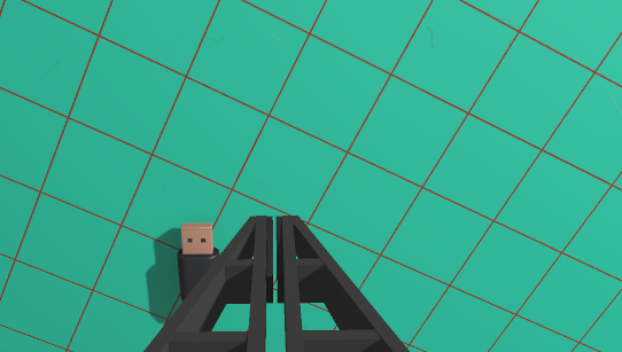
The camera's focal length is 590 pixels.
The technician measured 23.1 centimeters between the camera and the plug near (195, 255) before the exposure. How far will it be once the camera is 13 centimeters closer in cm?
10.1 centimeters

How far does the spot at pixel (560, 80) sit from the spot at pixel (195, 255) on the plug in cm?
About 15.3 centimeters

